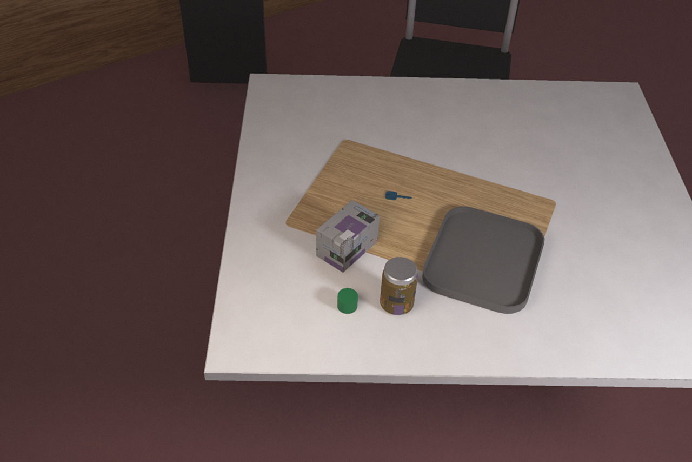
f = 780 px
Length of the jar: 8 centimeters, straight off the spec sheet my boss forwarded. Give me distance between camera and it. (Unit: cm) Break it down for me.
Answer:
True size = 8.0 cm (given)
Edge pixels: (396, 314), (401, 257)
Apparent size = √((401 − 396)² + (314 − 257)²) = 57 px
Depth = focal length × true size / apparent size = 780 × 8.0 / 57 = 109.5 cm
